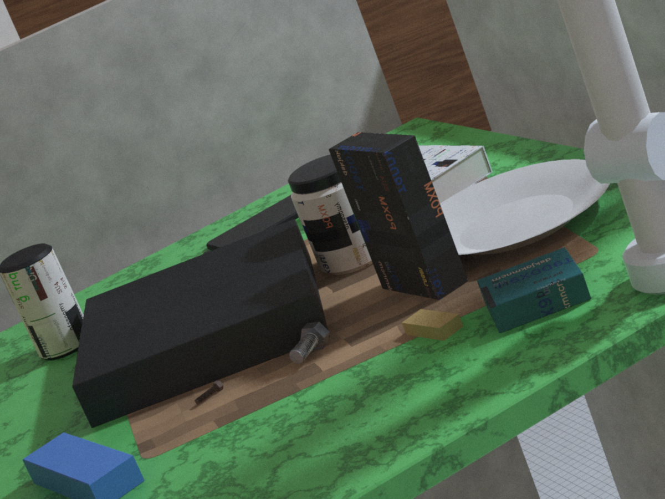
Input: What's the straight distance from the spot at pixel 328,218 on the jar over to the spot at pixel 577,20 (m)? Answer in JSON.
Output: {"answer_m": 0.46}
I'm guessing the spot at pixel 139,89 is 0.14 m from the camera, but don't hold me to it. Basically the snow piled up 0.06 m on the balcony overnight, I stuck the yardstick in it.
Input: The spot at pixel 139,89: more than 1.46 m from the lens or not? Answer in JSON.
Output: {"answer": true}
